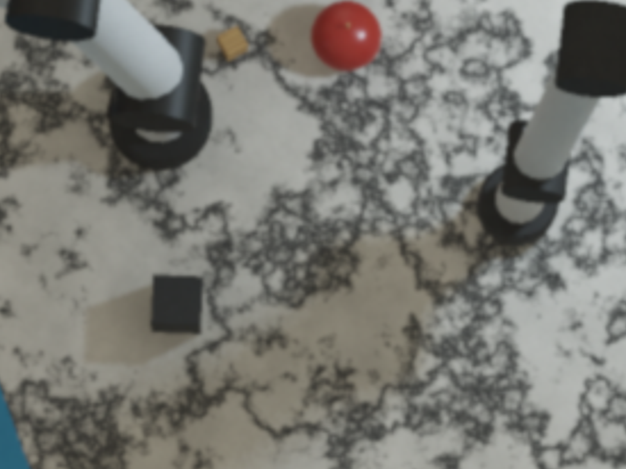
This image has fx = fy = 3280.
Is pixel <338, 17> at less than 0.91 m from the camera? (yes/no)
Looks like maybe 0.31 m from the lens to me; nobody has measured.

no

